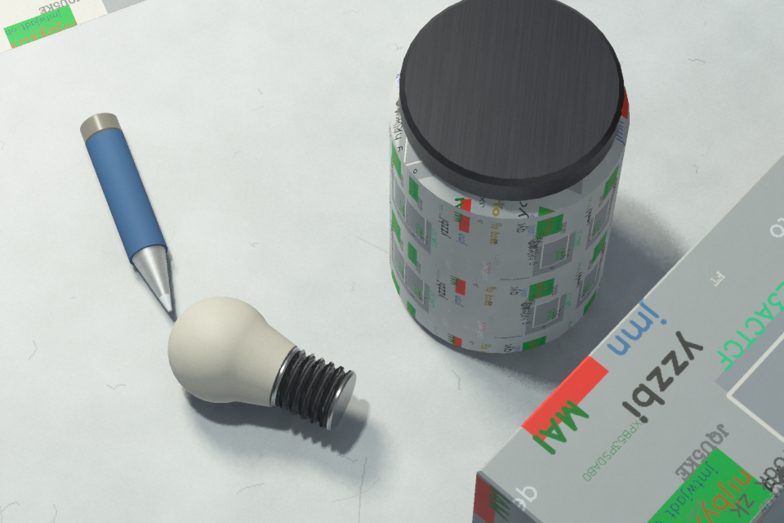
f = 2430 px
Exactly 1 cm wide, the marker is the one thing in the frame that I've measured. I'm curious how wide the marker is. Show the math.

Actual size ≈ 1.0 cm (as stated)
No estimate is needed, so the answer is 1.0 cm.
